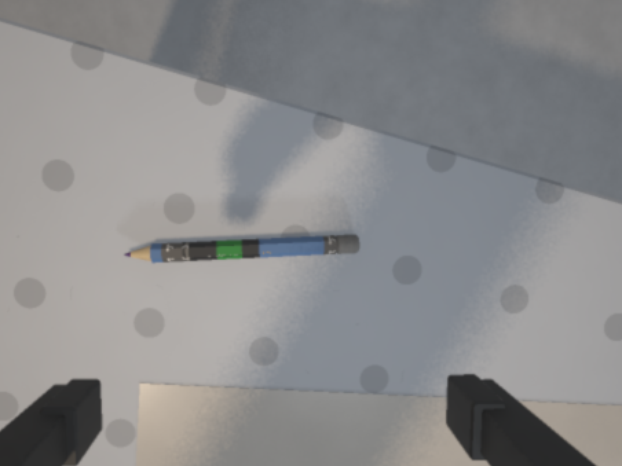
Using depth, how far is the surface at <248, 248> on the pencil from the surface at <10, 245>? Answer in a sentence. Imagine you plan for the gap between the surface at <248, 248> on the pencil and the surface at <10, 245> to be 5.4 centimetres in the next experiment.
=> The distance from the surface at <248, 248> on the pencil to the surface at <10, 245> is 11 centimetres.
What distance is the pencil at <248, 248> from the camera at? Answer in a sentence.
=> The pencil at <248, 248> is at a depth of 22.9 centimetres.
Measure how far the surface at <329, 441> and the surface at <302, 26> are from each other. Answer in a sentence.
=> The straight-line distance between the surface at <329, 441> and the surface at <302, 26> is 95 centimetres.
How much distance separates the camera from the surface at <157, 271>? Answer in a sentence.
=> Measured from the camera, the surface at <157, 271> is 23.3 centimetres away.
